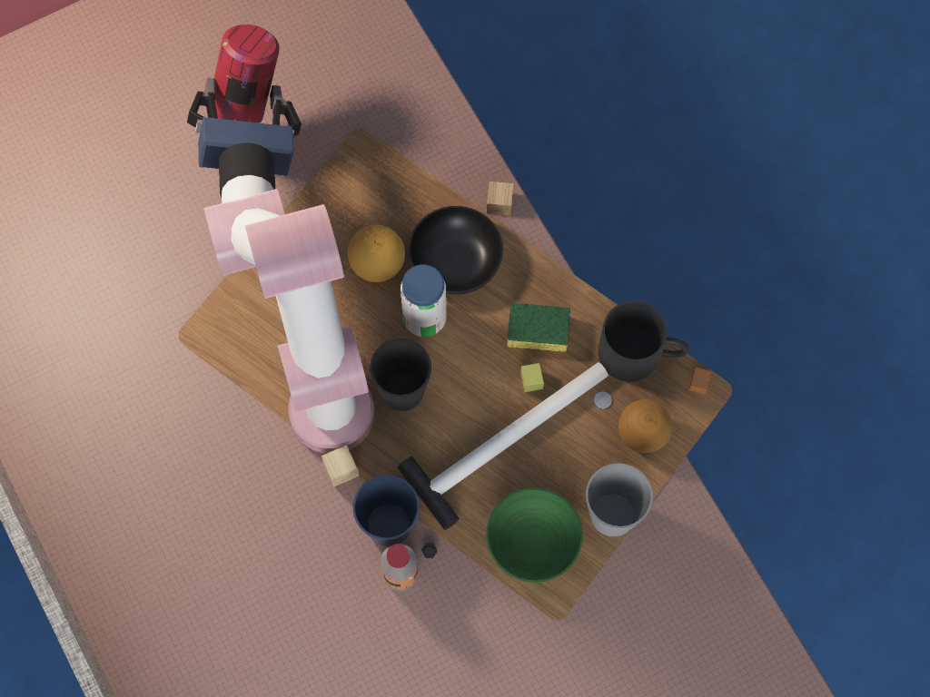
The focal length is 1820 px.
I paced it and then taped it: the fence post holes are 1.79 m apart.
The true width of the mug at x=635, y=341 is 0.11 m.
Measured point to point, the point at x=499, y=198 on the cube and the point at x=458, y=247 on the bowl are 0.09 m apart.
